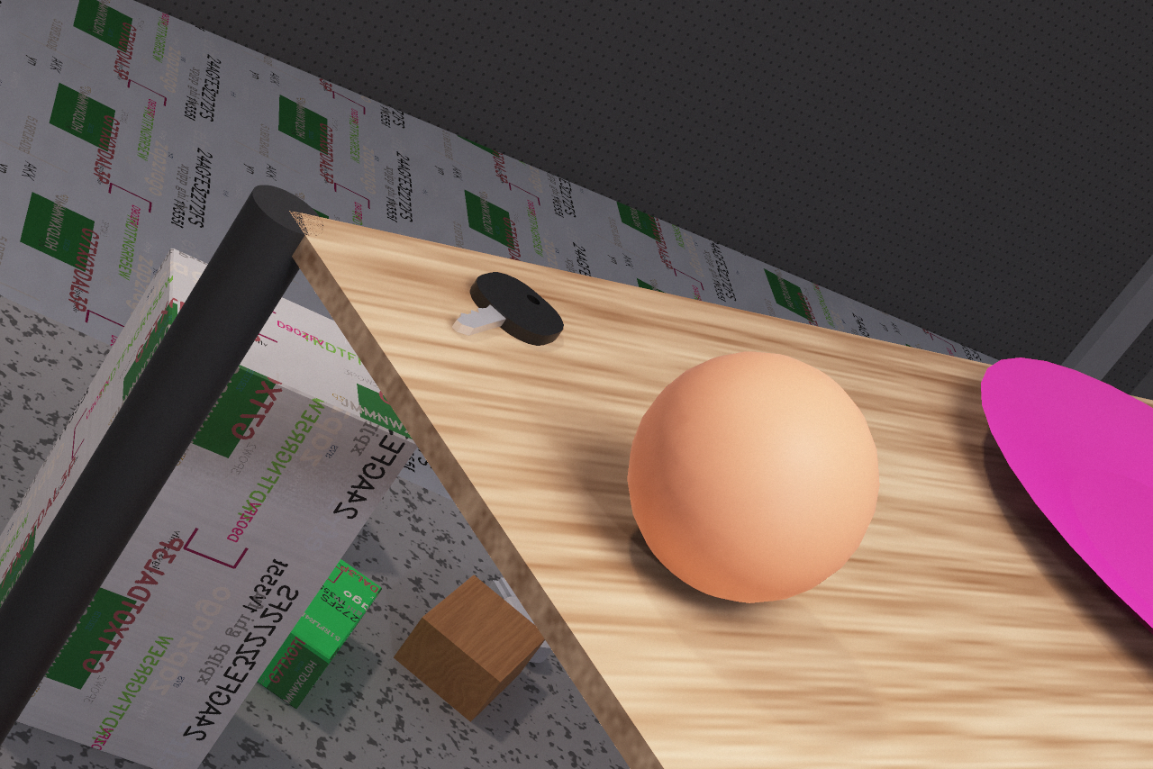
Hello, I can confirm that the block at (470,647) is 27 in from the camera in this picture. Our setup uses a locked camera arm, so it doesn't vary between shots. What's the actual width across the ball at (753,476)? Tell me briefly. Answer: 1.6 in wide.
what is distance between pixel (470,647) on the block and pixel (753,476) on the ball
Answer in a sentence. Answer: I get 14.5 in.
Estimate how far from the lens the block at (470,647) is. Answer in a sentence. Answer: You said it's 27 in.
